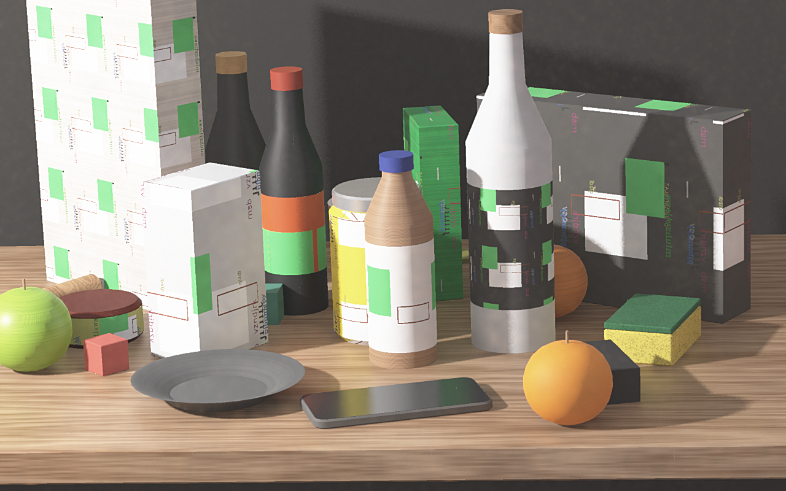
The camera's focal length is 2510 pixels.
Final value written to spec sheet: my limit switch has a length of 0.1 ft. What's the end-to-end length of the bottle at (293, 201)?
0.8 ft, roughly.

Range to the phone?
It's about 6.9 ft away.

